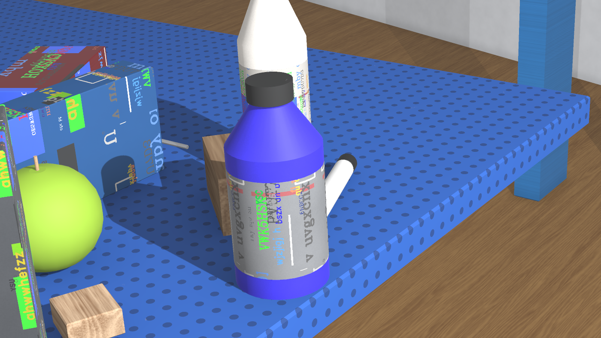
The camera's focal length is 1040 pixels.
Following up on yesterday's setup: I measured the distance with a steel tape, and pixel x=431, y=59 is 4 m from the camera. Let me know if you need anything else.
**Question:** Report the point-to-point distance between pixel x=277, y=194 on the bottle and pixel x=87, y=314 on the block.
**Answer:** 0.145 m.

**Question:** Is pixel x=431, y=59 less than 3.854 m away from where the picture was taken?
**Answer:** No.

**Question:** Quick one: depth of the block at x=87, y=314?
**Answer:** 0.674 m.

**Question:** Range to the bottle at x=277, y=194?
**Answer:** 0.683 m.

